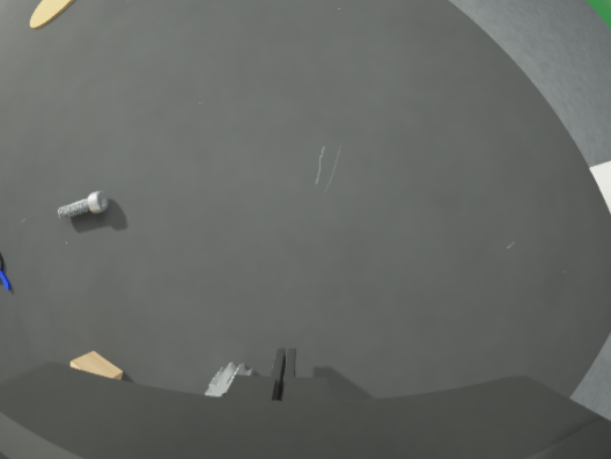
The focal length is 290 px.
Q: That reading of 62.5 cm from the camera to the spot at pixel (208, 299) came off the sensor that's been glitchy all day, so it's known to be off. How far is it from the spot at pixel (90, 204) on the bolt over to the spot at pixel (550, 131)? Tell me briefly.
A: Roughly 30.8 cm in a straight line.
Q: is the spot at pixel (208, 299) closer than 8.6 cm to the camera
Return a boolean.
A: False
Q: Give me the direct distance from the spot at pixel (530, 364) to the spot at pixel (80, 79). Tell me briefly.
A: I get 38.4 cm.
